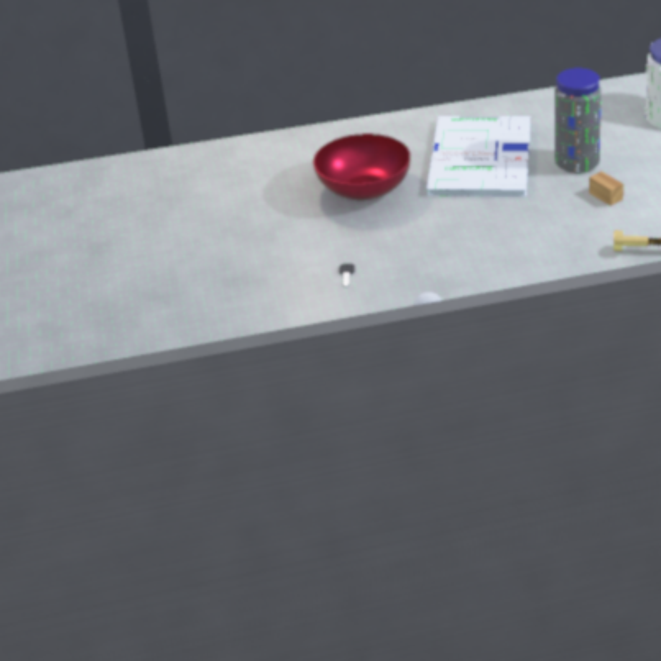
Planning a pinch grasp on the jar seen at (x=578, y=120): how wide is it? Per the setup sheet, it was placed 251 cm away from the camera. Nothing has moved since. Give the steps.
Distance from the camera ≈ 251.0 cm (from the question)
Opposite edges: (555, 121), (599, 121)
Apparent size = 599 - 555 = 44 px
Focal length ≈ 1520 px
Actual size = distance from the camera × apparent size / focal length = 251.0 × 44 / 1520 = 7.3 cm
